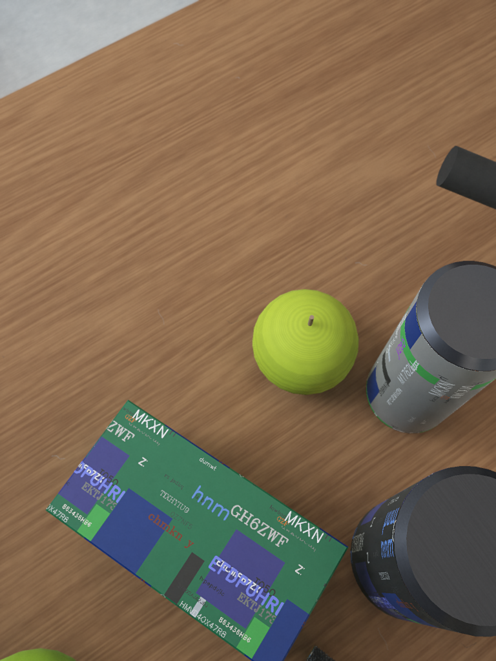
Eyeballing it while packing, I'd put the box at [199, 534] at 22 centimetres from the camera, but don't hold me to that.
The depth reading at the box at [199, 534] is 31 centimetres.
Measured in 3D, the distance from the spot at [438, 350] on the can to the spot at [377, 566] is 10.4 centimetres.
